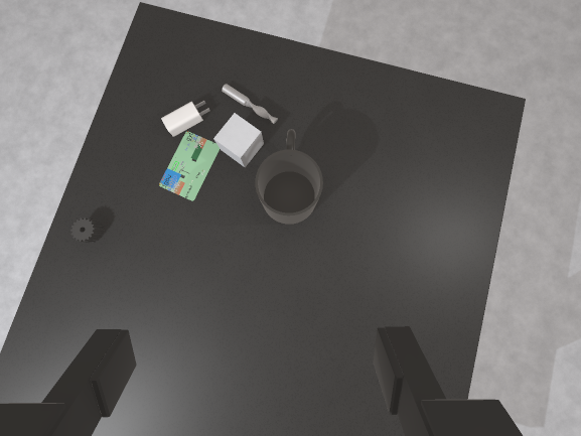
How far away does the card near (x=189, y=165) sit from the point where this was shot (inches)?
17.4 inches.
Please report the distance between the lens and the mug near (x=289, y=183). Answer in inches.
17.2 inches.
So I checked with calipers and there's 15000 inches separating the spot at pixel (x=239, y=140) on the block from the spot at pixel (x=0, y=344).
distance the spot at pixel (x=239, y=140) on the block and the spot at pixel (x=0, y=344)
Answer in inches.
Roughly 57 inches. The 15000 inches figure must have the wrong number or unit.
